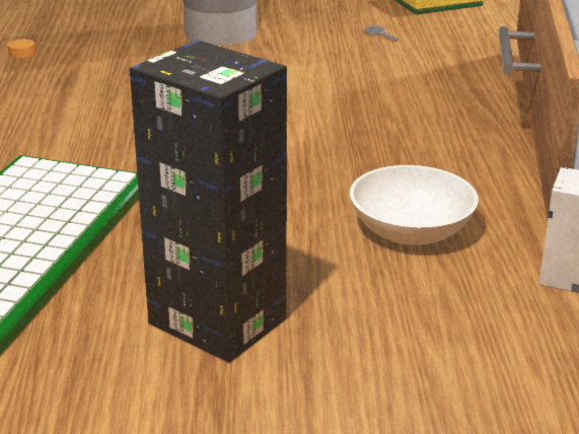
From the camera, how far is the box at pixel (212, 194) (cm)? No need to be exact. Approx. 67 cm
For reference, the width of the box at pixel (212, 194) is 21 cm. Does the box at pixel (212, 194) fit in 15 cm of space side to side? No
